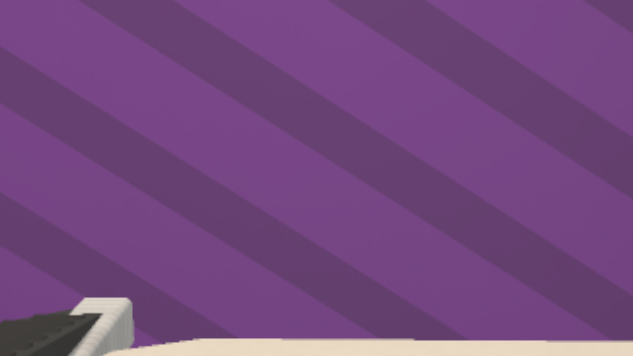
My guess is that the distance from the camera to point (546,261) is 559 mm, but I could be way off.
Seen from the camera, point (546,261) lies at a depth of 146 mm.
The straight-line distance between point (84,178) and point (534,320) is 97 mm.
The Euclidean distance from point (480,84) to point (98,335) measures 83 mm.
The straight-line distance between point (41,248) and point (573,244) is 109 mm.
